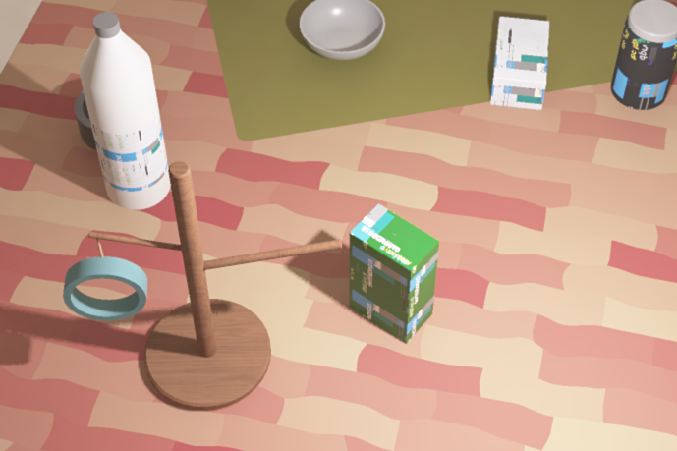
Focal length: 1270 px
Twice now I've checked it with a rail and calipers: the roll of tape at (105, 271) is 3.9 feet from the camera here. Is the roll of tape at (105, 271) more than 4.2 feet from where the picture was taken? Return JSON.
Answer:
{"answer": false}
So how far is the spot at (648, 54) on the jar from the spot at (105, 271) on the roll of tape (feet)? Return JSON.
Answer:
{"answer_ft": 2.3}
